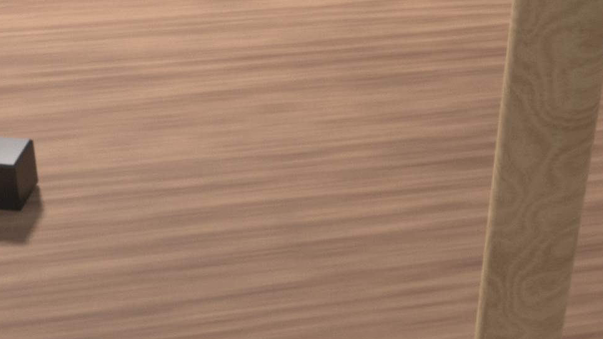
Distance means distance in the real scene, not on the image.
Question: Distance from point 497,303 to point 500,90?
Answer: approximately 16.1 inches

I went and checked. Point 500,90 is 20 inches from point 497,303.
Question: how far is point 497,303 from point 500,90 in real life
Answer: 20 inches

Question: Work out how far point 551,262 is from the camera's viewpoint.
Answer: approximately 14.2 inches

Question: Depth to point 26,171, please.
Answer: approximately 28.3 inches

